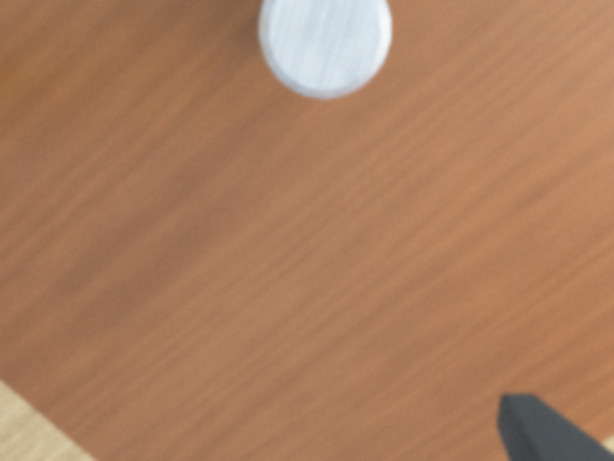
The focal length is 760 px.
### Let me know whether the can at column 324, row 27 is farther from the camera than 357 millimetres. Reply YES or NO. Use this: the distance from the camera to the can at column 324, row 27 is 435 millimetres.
YES

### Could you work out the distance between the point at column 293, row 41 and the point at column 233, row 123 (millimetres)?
I get 212 millimetres.

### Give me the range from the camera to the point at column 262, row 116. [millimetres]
640 millimetres from the camera.

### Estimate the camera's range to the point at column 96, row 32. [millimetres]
619 millimetres.

